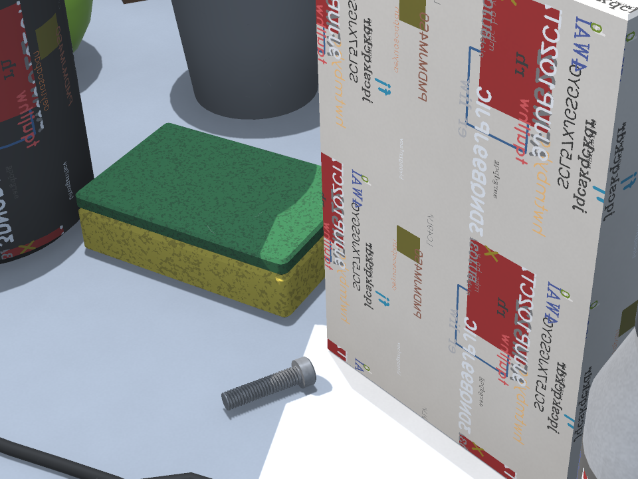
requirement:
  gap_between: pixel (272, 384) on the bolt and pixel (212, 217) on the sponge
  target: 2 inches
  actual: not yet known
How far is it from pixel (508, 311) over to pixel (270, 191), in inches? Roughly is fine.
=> 5 inches.
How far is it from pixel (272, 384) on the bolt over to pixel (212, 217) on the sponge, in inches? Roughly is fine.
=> 3 inches.
